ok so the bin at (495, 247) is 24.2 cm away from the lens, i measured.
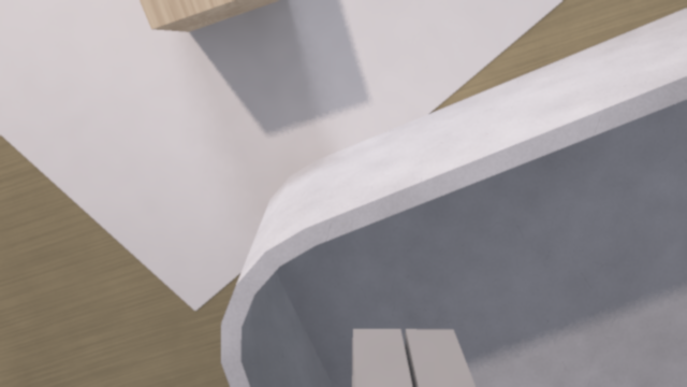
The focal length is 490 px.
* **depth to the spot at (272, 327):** 20.7 cm.
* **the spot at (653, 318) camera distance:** 25.6 cm.
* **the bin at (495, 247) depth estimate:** 24.2 cm.
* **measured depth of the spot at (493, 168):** 14.3 cm.
